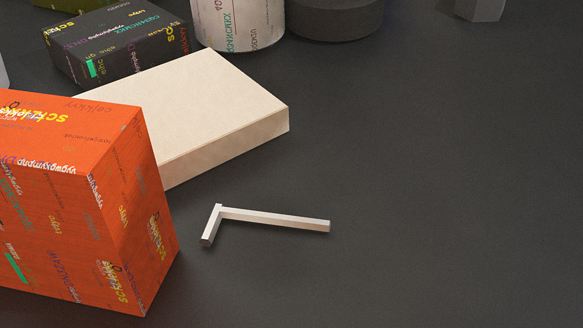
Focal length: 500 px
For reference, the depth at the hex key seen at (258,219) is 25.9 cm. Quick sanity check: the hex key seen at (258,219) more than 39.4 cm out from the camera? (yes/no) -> No
